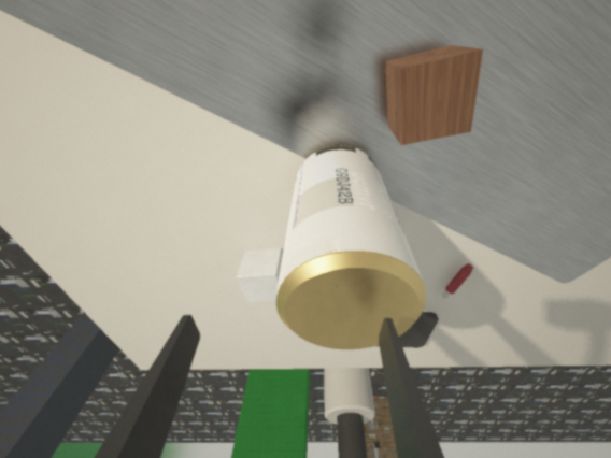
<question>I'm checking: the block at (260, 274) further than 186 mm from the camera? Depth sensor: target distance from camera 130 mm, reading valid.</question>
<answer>nope</answer>
